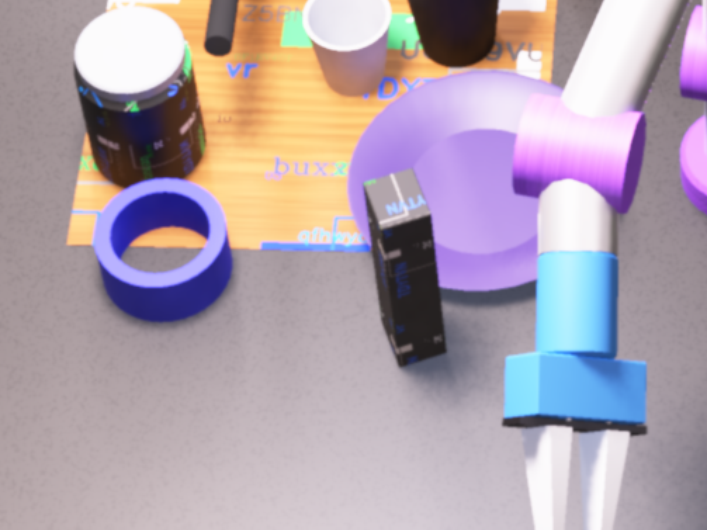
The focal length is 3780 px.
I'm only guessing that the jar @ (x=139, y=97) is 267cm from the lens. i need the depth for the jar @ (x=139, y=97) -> 287cm.
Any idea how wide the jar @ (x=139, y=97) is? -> 9cm.
